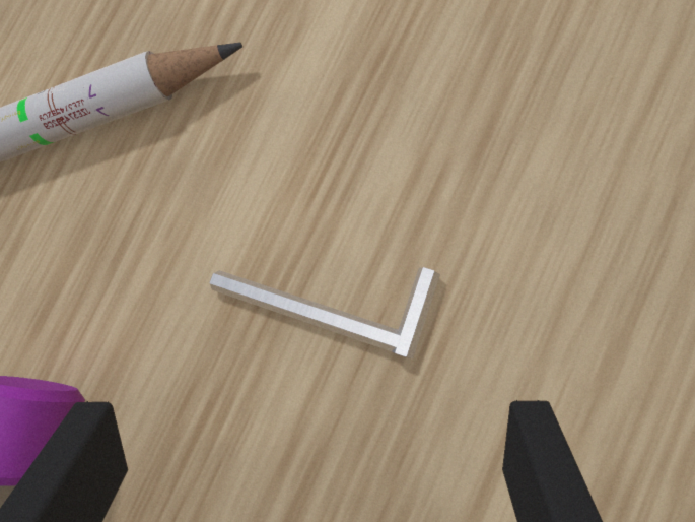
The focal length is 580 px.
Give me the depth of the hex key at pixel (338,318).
159 millimeters.
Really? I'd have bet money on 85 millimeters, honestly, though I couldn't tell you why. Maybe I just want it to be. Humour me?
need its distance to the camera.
159 millimeters.
